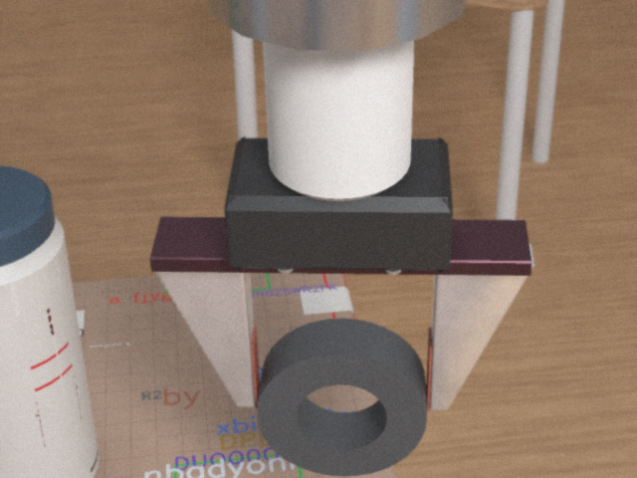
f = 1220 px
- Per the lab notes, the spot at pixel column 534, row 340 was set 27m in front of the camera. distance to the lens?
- Roughly 1.674m. The 27m figure must have the wrong number or unit.
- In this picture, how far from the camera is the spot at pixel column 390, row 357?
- 0.421m
